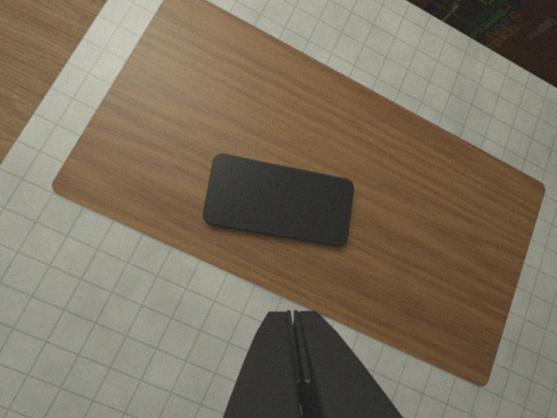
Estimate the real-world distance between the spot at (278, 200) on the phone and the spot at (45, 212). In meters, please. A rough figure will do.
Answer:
0.22 meters.
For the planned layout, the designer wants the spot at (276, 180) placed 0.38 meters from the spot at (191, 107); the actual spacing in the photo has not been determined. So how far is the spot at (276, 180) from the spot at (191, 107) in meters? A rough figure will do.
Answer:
0.11 meters.
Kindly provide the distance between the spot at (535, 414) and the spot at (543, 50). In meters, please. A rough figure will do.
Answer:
0.62 meters.
